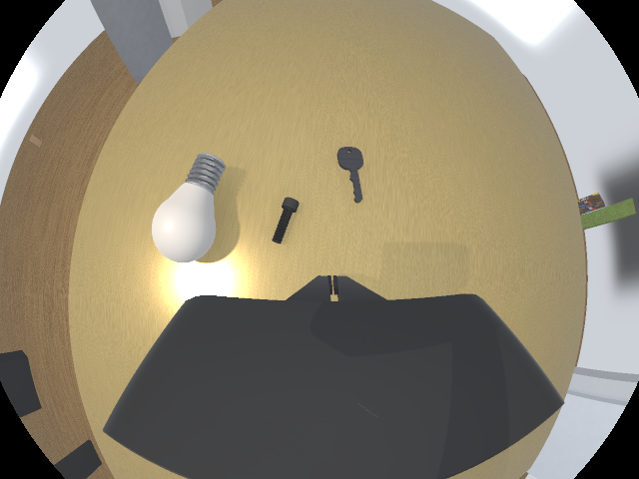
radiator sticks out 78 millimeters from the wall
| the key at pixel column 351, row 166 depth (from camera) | 184 millimeters |
